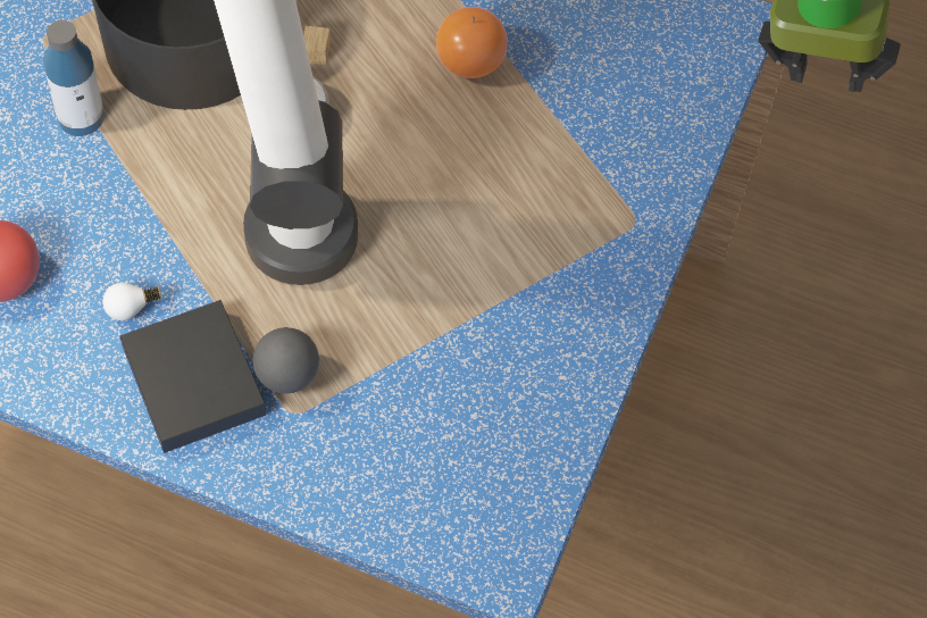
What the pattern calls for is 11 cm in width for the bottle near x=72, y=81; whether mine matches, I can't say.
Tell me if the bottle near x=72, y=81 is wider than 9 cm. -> nope
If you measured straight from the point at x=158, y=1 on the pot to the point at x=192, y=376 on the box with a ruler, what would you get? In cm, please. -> 49 cm
